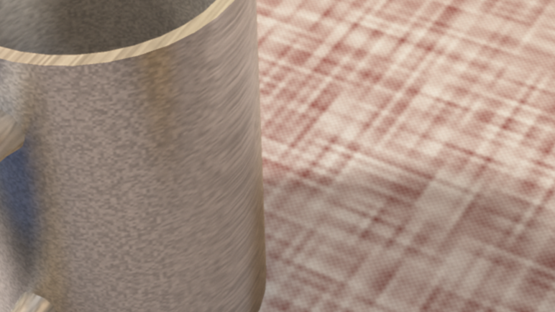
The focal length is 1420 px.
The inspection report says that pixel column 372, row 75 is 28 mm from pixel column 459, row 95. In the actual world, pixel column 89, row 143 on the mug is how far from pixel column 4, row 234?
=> approximately 44 mm
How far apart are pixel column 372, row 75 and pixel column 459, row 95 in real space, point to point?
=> 28 mm
